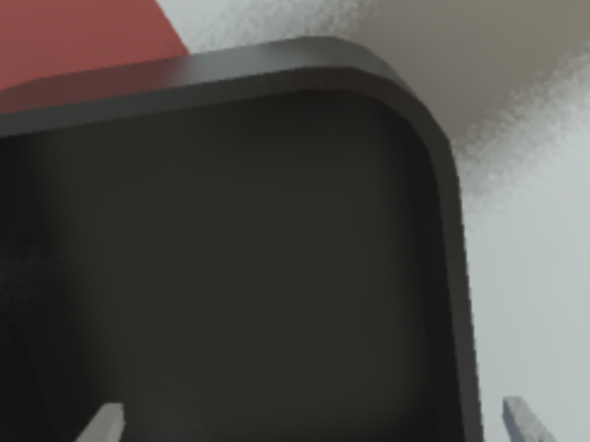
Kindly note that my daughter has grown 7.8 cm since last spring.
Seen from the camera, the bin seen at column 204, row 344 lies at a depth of 29.1 cm.
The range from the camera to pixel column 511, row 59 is 25.6 cm.
